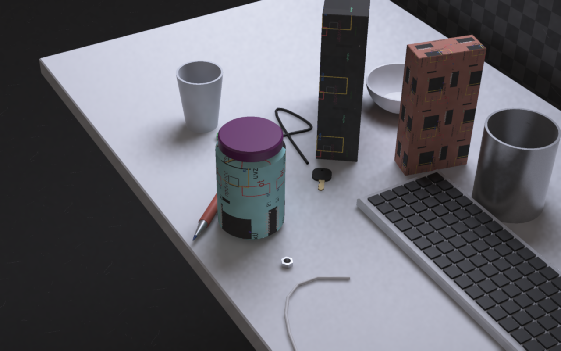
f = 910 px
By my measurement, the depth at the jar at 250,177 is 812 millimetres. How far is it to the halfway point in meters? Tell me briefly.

That would be 0.406 m.

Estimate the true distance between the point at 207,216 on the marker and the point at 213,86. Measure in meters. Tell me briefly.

It comes to 0.164 m.

